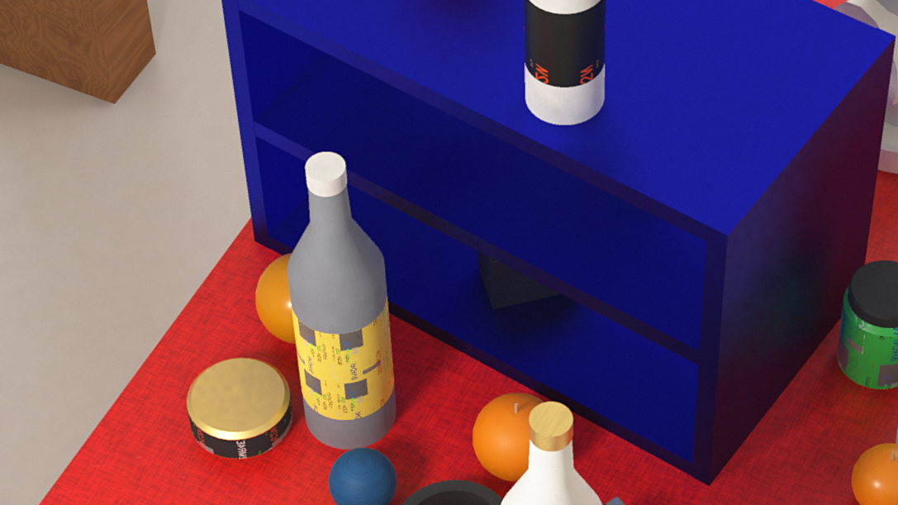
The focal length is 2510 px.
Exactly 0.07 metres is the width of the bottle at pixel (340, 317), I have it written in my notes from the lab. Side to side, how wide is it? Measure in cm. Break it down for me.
True size: about 7.0 cm (given)
No estimate is needed, so the answer is 7.0 cm.
